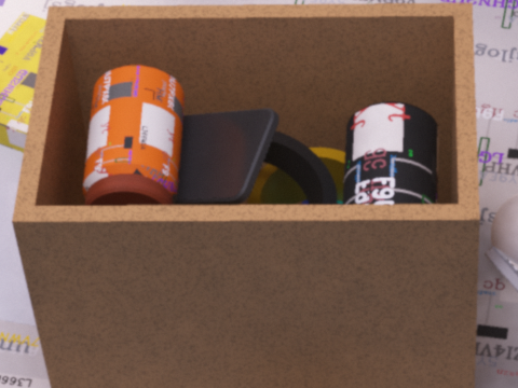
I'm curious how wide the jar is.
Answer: 0.06 m.
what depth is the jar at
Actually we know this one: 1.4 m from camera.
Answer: 1.4 m.
